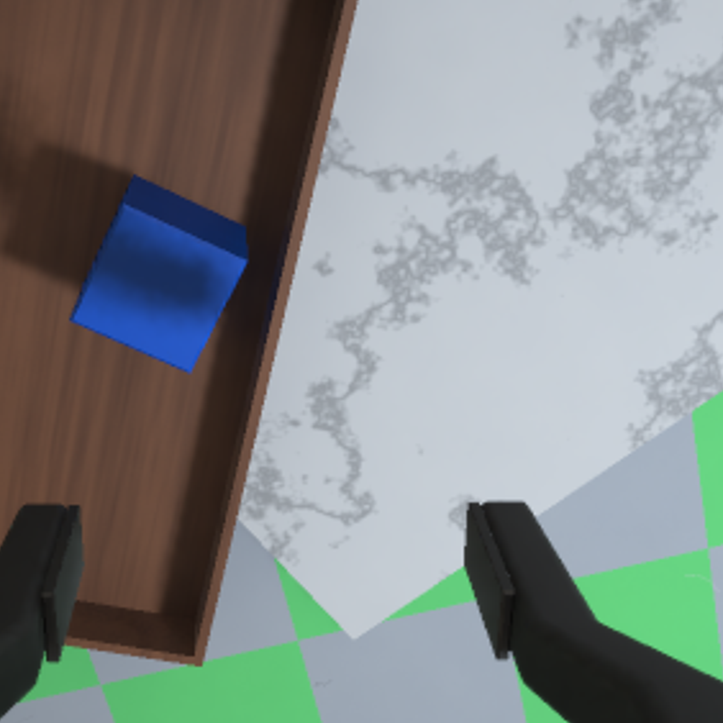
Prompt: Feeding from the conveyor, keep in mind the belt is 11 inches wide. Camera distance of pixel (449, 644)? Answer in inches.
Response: around 12.1 inches

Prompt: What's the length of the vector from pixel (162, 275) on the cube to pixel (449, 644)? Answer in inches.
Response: around 5.8 inches

